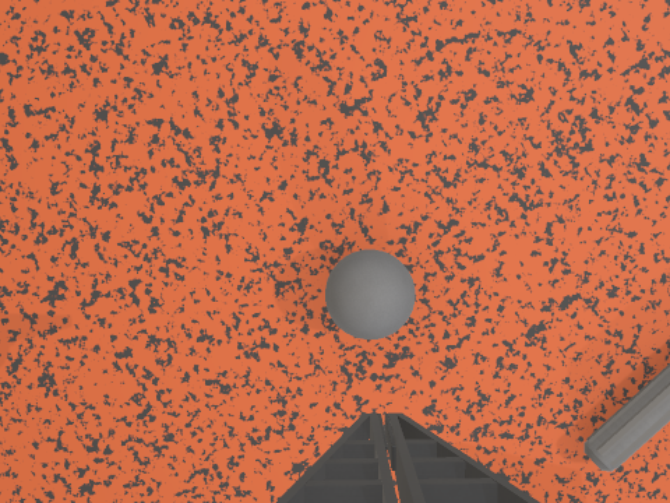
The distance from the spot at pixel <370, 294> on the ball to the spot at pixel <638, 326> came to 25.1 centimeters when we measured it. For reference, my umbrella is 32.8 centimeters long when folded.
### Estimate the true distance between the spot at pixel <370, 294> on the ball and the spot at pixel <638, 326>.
25.1 centimeters

